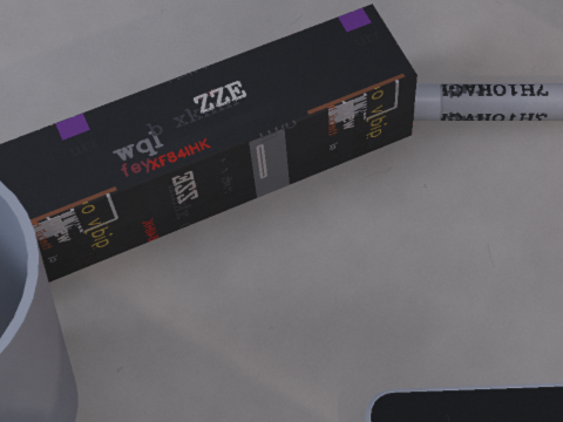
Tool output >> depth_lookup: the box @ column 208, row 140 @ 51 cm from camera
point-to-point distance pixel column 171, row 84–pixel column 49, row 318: 15.3 cm
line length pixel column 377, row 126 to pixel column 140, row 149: 11.9 cm
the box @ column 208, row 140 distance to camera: 51 cm
